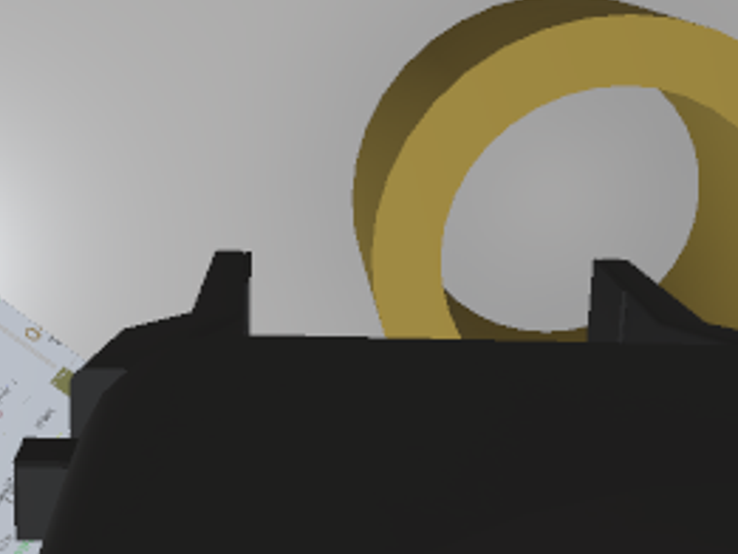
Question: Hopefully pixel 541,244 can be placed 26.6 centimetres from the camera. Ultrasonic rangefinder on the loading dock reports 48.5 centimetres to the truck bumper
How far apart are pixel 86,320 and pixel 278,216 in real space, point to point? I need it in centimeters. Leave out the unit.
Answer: 5.9

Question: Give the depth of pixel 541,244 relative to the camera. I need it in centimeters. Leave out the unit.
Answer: 29.9

